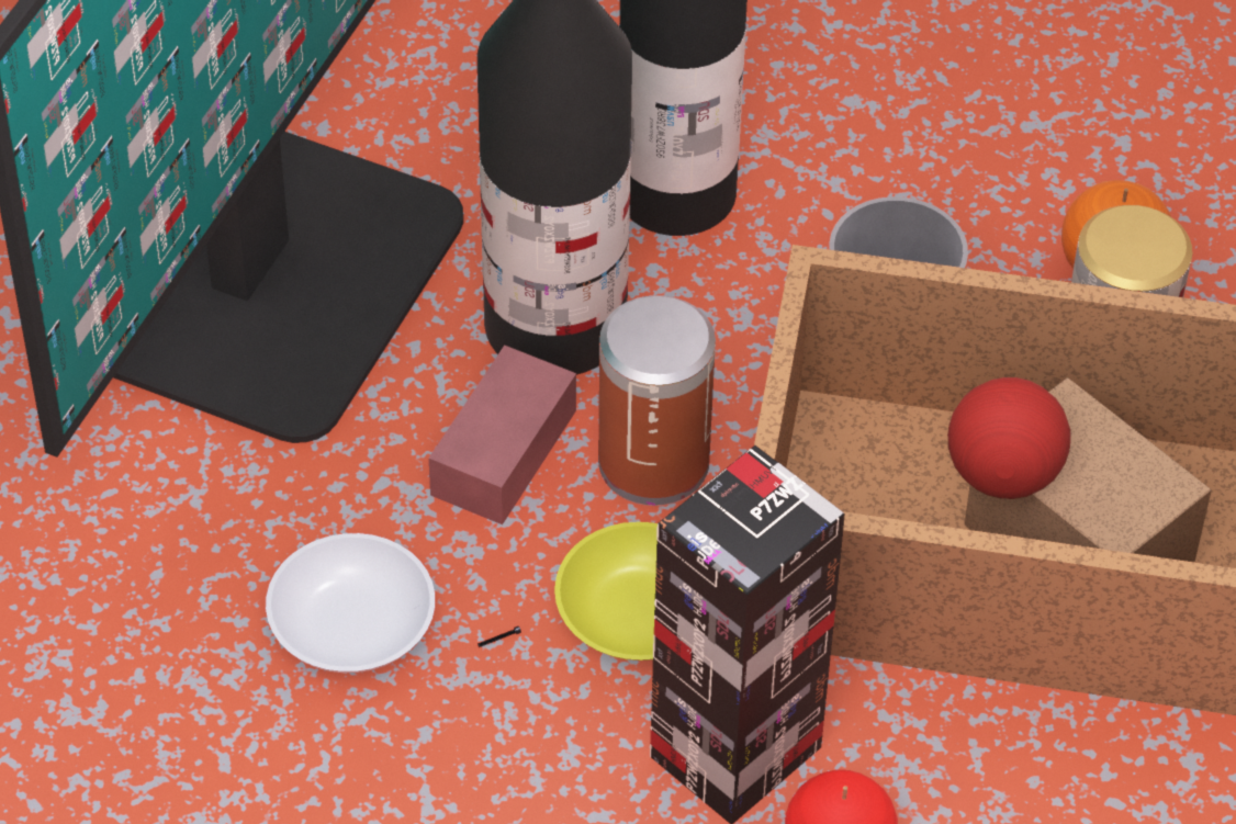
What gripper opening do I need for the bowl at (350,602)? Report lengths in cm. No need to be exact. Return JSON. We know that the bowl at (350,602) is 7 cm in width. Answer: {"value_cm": 7}
